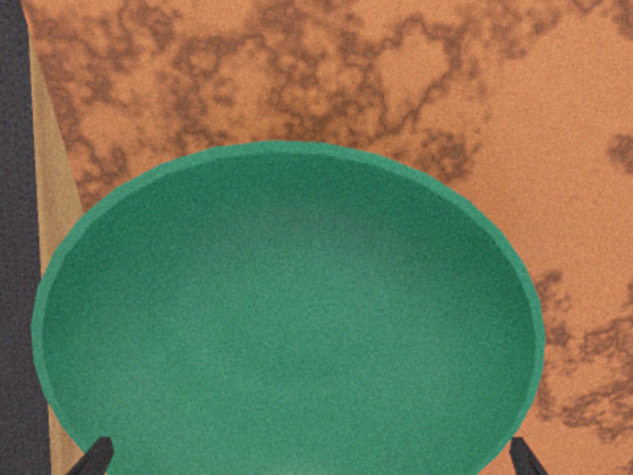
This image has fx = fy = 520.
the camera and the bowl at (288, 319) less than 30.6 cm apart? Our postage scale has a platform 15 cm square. Yes.
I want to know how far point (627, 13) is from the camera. Around 14.8 cm.
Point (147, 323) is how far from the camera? Around 19.1 cm.
